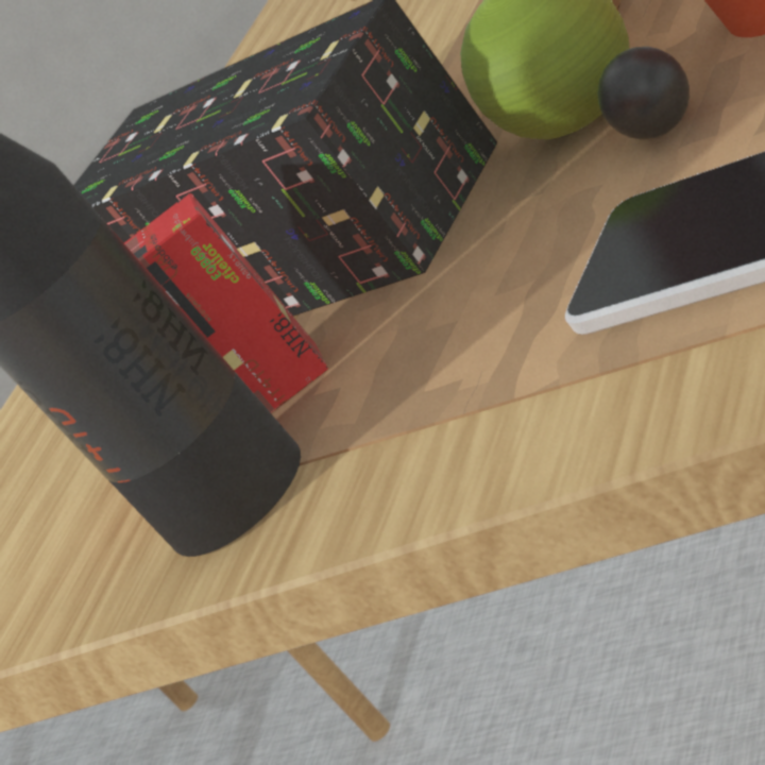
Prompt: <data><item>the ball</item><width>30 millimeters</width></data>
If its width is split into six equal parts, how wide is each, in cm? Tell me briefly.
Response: Going by the figure you gave, it's 0.5 cm.

